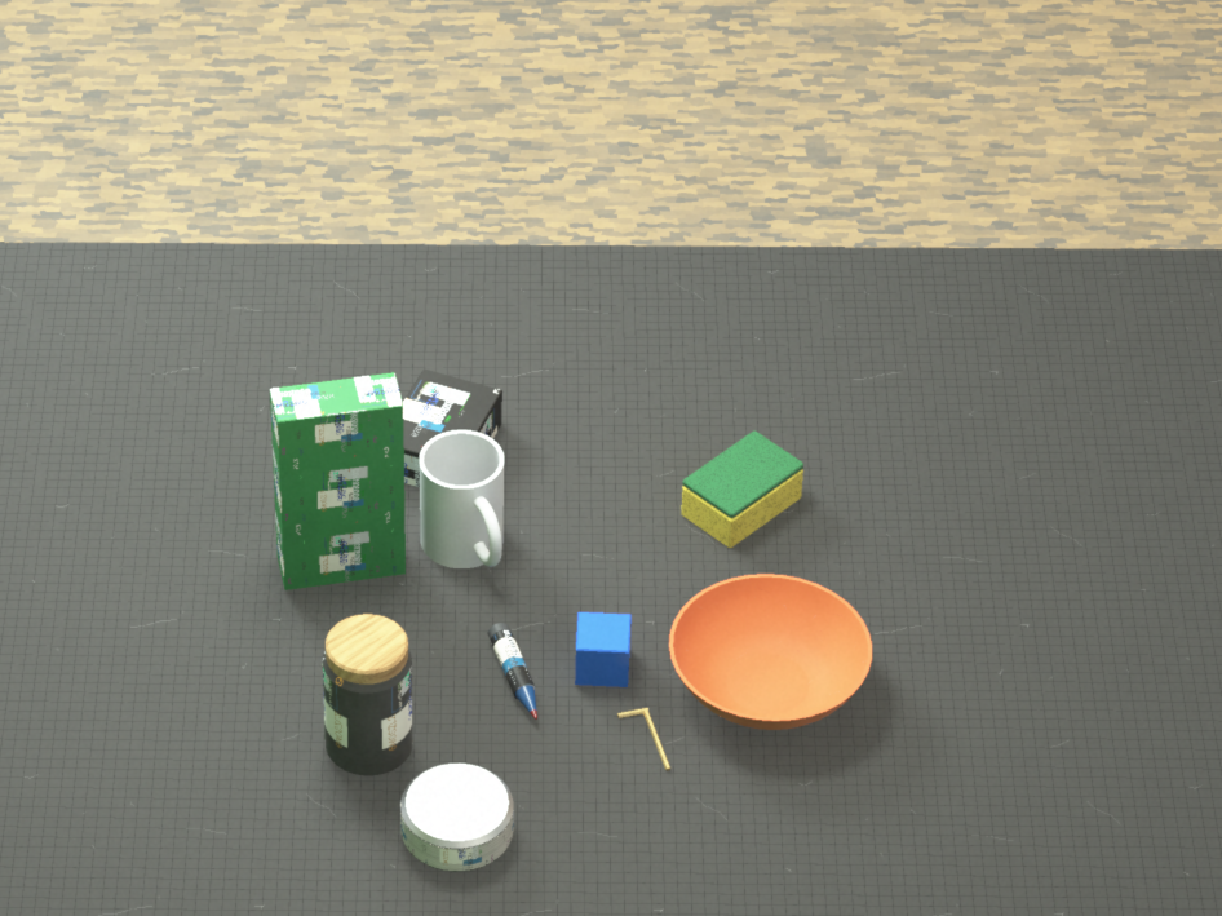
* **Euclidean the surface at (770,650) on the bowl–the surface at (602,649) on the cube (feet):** 0.5
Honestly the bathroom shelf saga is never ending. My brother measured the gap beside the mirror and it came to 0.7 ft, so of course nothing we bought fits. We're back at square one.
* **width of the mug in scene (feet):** 0.2
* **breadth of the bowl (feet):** 0.5
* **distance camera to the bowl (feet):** 10.7
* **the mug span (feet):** 0.4
